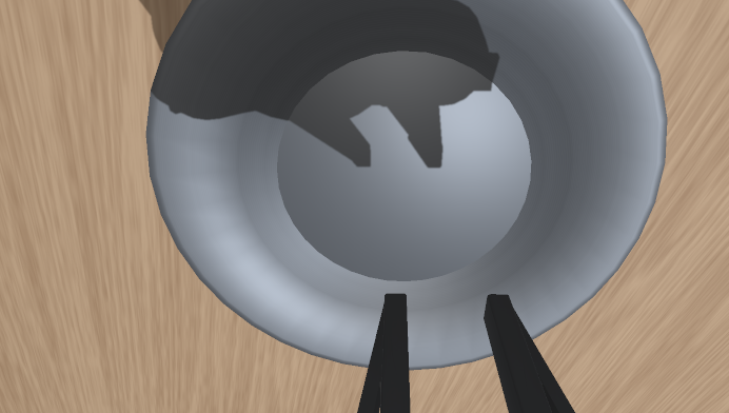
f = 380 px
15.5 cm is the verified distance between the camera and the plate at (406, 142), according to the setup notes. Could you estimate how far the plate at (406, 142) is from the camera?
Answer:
15.5 cm
